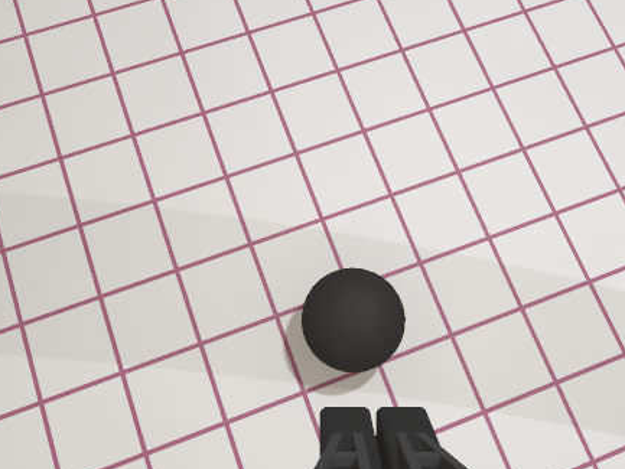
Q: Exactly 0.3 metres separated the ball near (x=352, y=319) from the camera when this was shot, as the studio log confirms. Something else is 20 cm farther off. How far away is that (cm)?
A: 50 cm.
